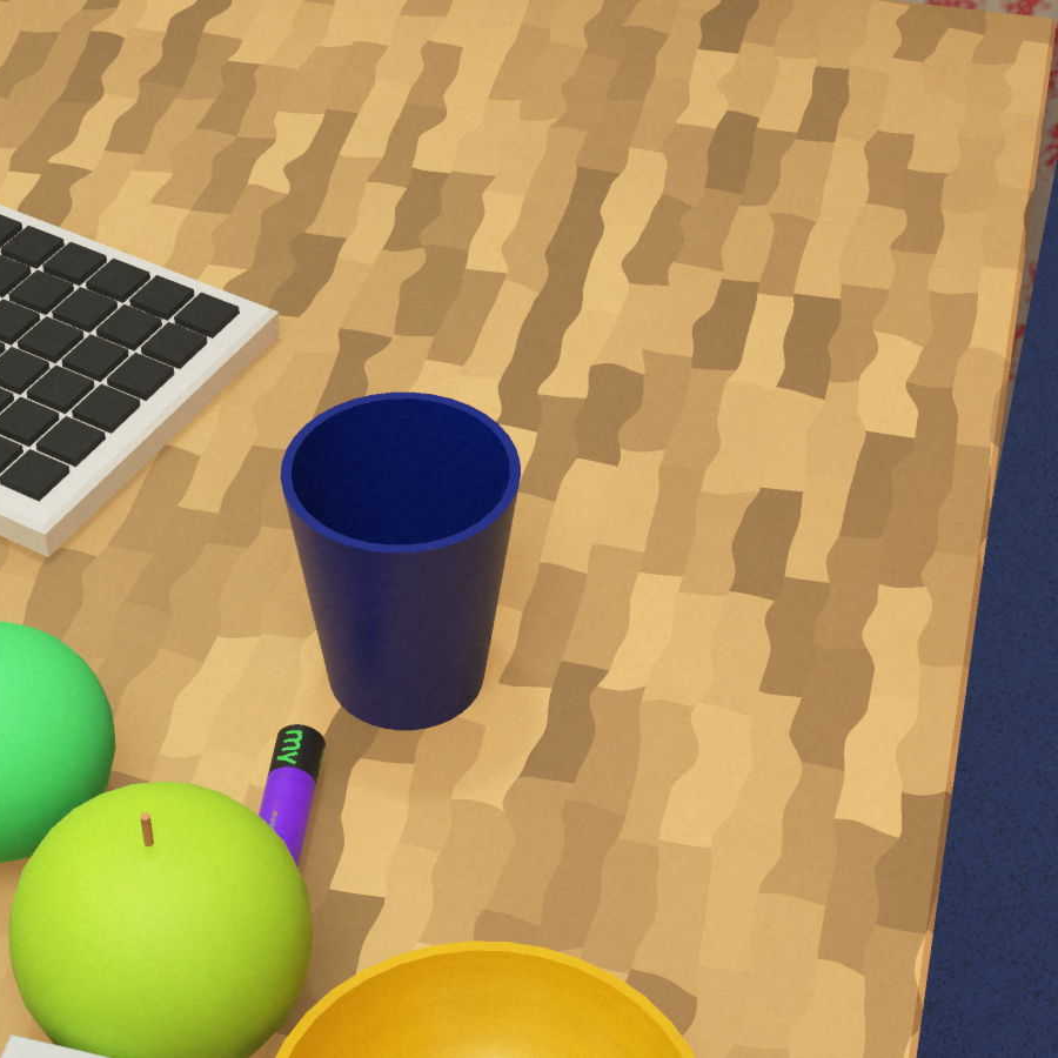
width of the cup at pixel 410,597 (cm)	6
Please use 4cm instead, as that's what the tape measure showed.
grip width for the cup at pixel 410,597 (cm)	4
